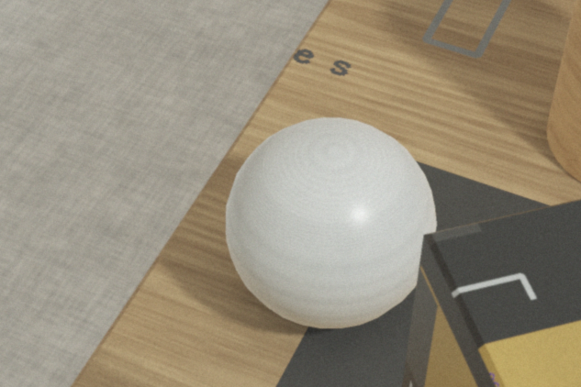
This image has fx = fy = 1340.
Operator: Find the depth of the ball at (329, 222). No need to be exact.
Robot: 33 cm
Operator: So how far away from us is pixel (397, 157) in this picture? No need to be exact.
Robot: 35 cm
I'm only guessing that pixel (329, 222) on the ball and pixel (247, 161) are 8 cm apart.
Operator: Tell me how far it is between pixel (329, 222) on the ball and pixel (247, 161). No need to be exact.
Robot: 3 cm
